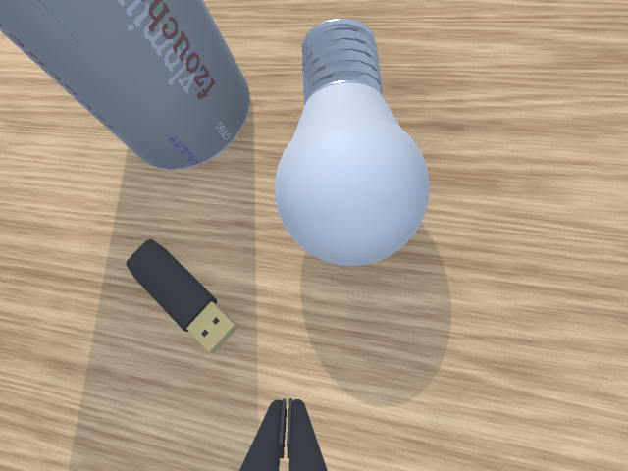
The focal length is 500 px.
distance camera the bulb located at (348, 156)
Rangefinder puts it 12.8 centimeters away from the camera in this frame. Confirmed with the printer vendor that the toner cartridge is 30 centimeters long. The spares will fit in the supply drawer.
12.8 centimeters

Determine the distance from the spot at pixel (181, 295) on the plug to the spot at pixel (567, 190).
13.1 centimeters

